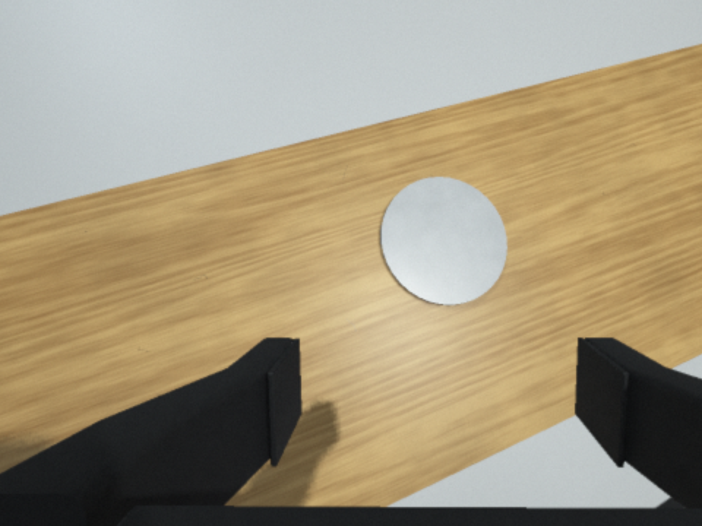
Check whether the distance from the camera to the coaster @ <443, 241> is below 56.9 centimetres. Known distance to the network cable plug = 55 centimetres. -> yes
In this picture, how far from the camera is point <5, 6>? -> 35.6 centimetres
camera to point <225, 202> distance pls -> 34.8 centimetres
